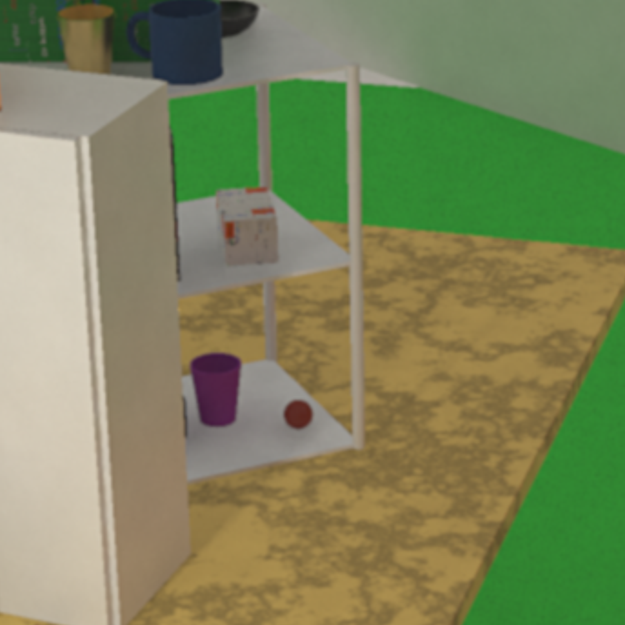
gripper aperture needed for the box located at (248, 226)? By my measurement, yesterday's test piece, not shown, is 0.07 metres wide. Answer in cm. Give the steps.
Depth ≈ 297.4 cm
Edges: (219, 228), (277, 224)
Apparent span = √((277 - 219)² + (228 - 224)²) = 58 px
Focal length ≈ 2360 px
Actual span = depth × apparent span / focal length = 297.4 × 58 / 2360 = 7.3 cm
